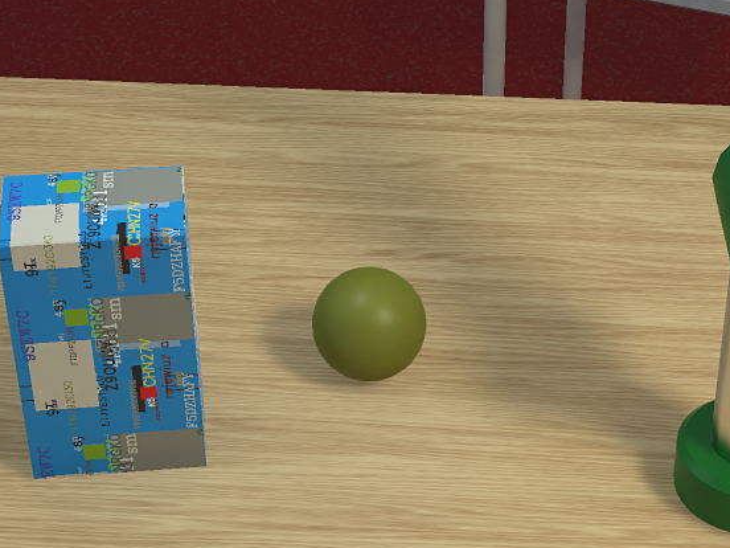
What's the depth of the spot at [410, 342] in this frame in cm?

Approximately 119.1 cm.

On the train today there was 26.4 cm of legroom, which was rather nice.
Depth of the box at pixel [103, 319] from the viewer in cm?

The box at pixel [103, 319] sits about 109.7 cm away.

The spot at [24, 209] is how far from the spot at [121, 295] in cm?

It comes to 6.7 cm.

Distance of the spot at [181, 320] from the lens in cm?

Approximately 110.2 cm.

